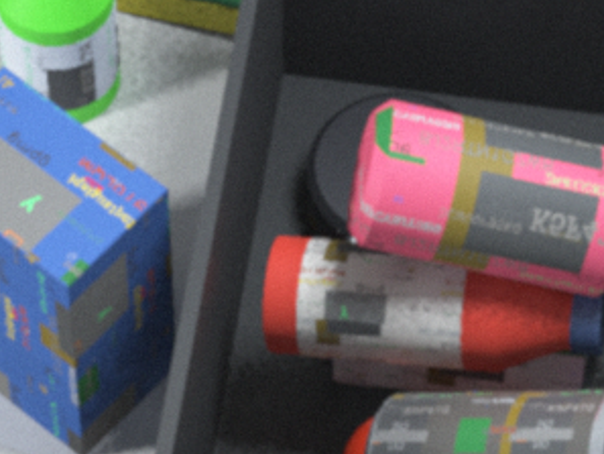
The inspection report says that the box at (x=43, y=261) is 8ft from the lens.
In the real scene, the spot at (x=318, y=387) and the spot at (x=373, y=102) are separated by 0.5ft, point to point.
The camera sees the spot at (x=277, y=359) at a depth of 8.6ft.
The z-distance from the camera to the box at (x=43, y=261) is 8ft.
